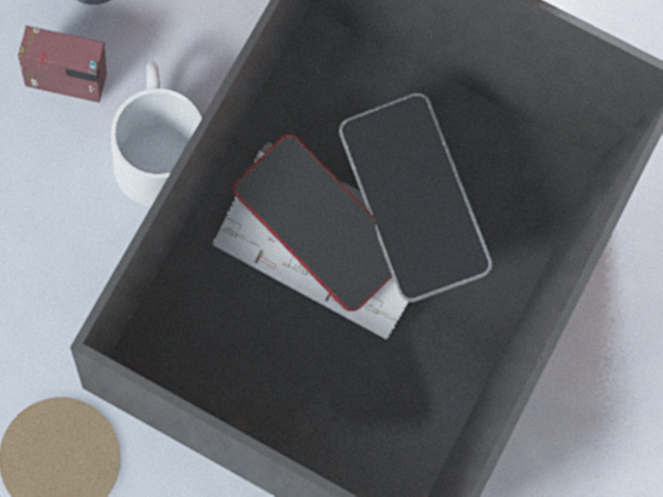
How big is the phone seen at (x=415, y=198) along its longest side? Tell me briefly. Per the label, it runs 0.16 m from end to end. The true length of the phone seen at (x=415, y=198), not its pixel size, is 0.16 m.
